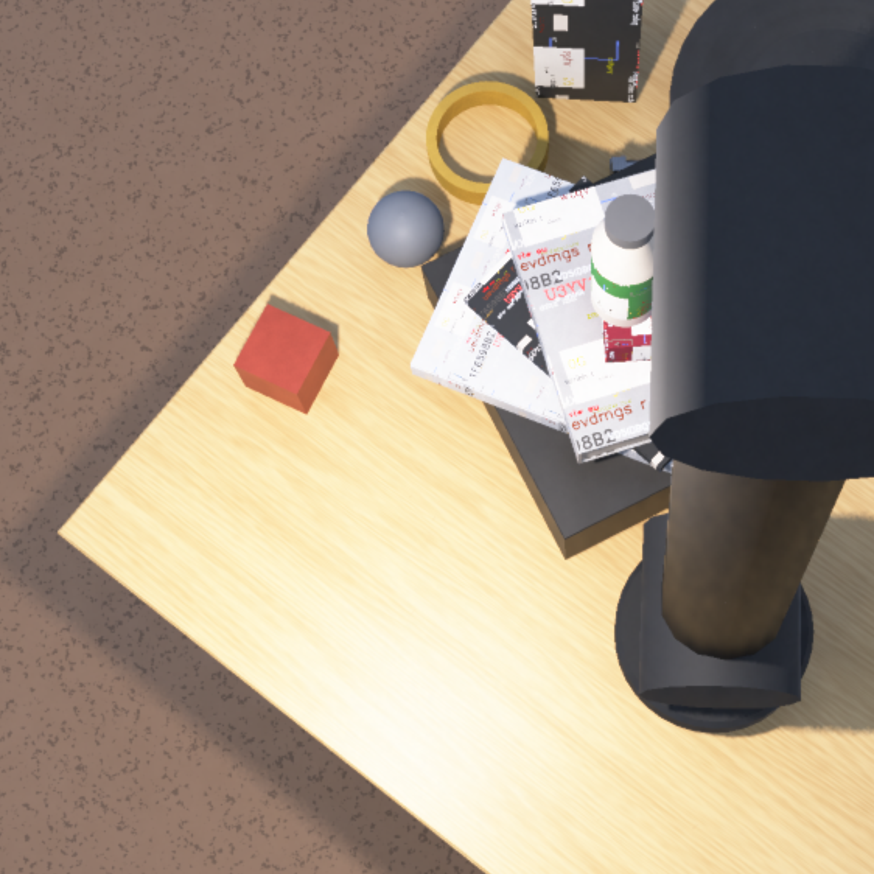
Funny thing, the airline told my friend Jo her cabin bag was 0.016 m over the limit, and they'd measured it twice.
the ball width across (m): 0.055
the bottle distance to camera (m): 1.105
